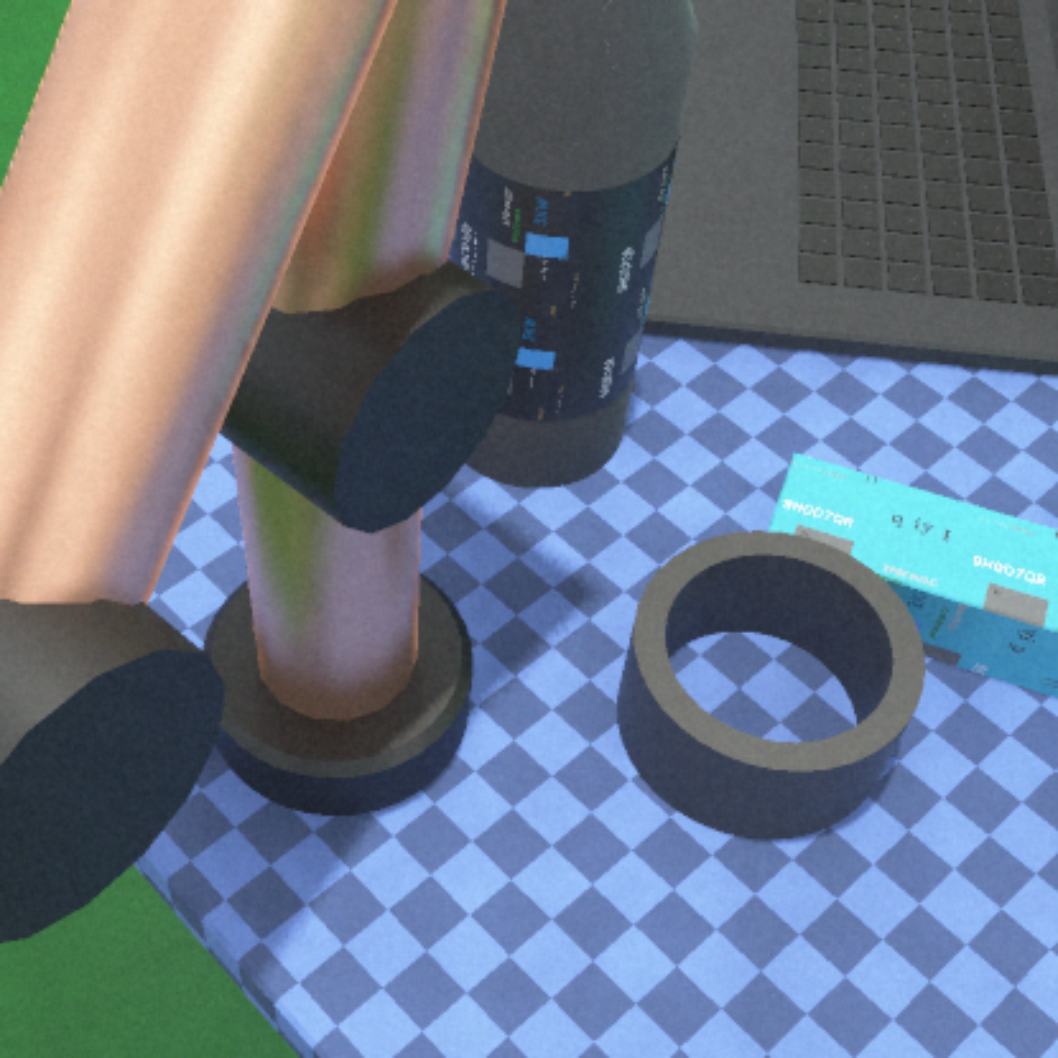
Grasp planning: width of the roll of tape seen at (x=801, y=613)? 9.3 centimetres
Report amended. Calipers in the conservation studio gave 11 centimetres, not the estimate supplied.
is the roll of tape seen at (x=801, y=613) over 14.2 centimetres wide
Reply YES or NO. NO
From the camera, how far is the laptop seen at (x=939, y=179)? 84.6 centimetres
